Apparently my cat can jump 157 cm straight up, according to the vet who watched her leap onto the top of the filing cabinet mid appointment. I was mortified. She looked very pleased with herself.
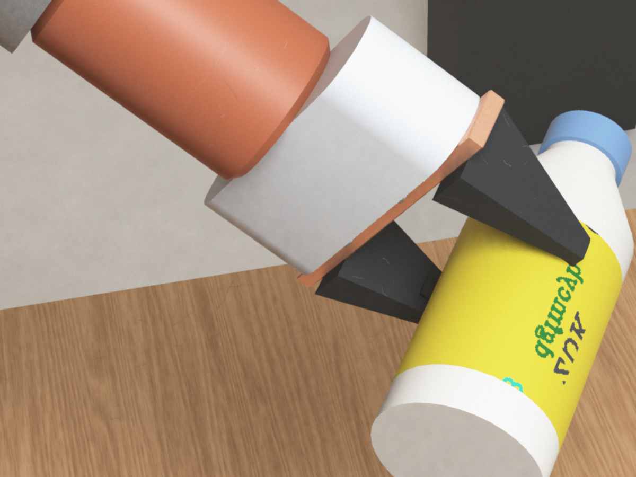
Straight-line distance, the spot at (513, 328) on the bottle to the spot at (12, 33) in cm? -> approximately 17 cm
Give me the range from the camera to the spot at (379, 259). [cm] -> approximately 64 cm
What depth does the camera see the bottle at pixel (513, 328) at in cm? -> approximately 59 cm
